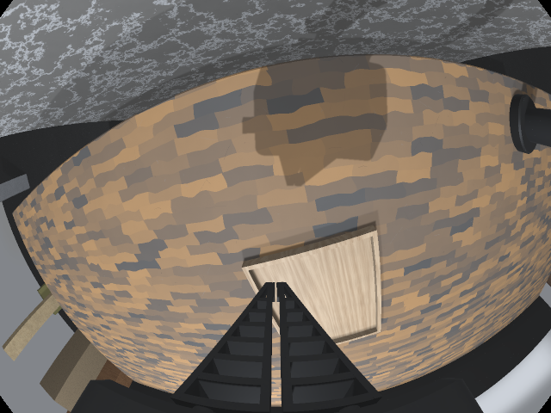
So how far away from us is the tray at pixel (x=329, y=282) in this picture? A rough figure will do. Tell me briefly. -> Maybe 9 inches.
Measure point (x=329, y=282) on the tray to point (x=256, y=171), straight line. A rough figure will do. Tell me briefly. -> I get 6 inches.
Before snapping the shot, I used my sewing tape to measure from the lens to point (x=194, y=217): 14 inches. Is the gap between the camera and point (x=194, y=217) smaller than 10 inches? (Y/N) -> N
